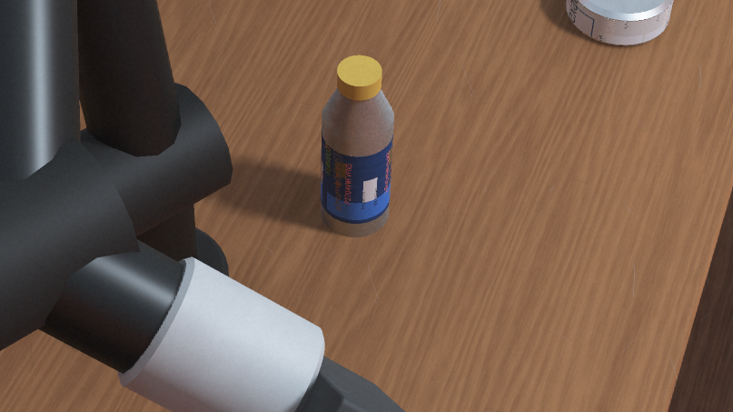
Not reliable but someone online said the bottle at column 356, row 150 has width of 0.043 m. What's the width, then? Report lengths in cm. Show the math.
Depth ≈ 118.2 cm
Edges: (322, 145), (392, 147)
Span in pixels = √((392 − 322)² + (147 − 145)²) = 70 px
Focal length ≈ 1720 px
True span = depth × span in pixels ÷ focal length = 118.2 × 70 ÷ 1720 = 4.8 cm
